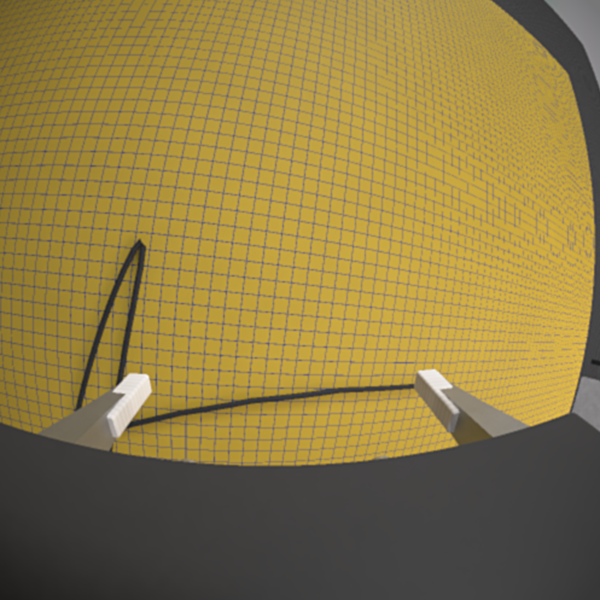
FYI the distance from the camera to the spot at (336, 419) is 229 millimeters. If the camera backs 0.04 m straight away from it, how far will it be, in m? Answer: 0.269 m
